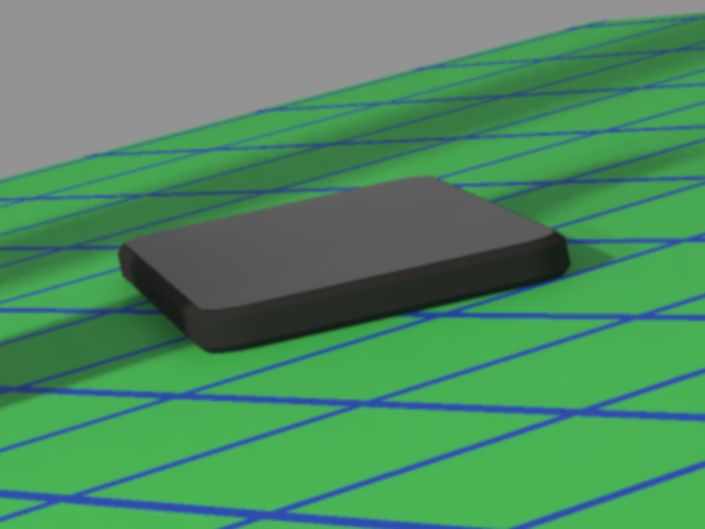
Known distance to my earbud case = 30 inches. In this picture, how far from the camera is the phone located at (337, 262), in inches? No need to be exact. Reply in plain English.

That's 33 inches.

